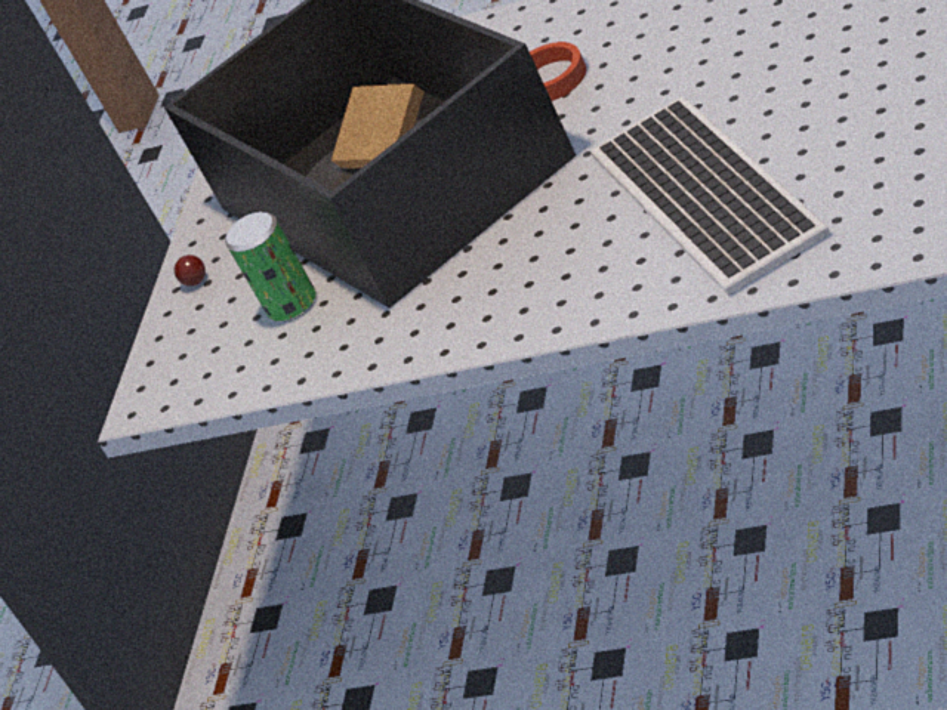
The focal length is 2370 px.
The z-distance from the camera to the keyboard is 2.65m.
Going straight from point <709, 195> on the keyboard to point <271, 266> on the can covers 0.52m.
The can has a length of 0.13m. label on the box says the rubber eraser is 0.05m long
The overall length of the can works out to 0.13m.
